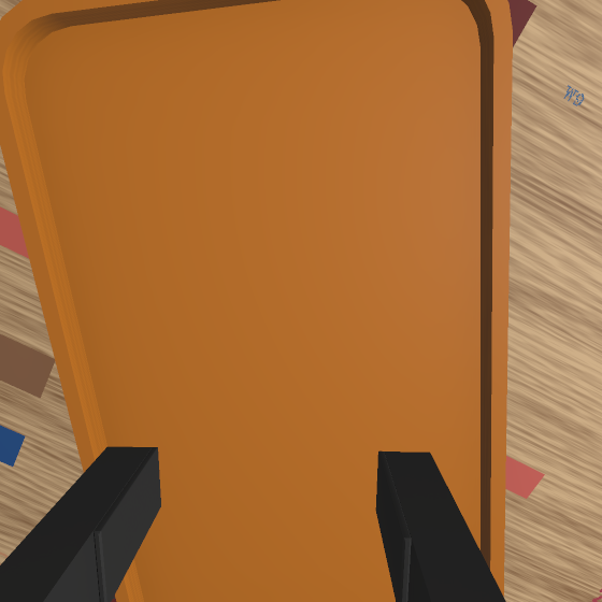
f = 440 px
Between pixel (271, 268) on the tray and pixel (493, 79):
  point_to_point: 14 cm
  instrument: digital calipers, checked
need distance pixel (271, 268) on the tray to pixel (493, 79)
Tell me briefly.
Based on your figure, 14 cm.
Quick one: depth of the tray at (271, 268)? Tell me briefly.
24.2 cm.
